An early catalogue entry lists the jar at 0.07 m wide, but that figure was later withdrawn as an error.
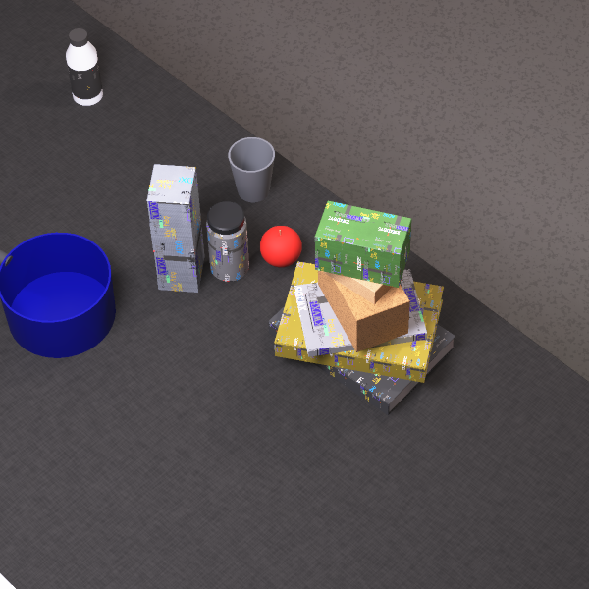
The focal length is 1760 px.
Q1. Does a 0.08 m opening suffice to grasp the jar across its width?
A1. yes

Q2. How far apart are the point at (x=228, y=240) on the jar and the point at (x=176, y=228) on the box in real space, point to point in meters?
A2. 0.09

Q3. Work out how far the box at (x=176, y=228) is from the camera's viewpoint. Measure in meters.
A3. 2.6

